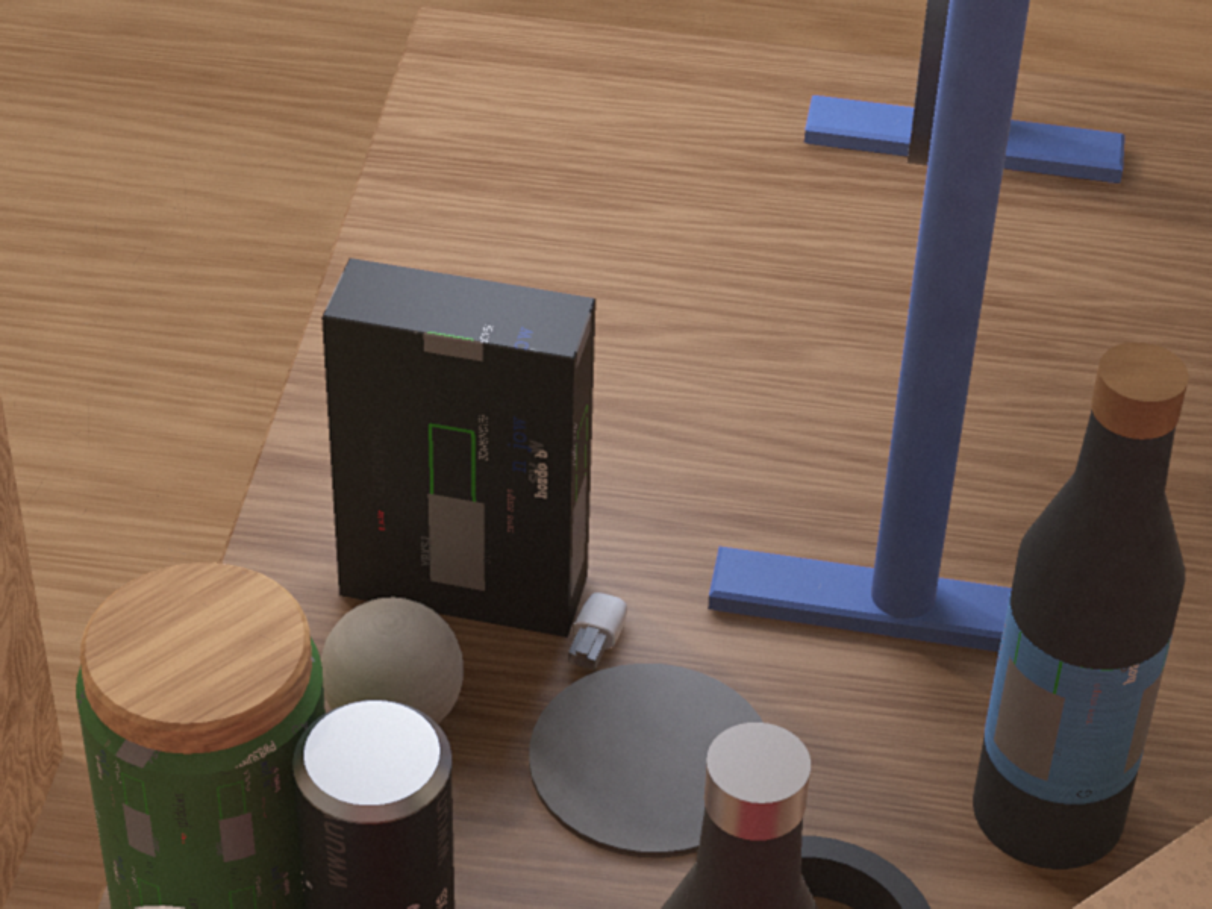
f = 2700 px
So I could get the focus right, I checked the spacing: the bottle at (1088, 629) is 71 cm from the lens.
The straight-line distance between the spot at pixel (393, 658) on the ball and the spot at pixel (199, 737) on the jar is 12 cm.
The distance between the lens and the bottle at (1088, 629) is 71 cm.
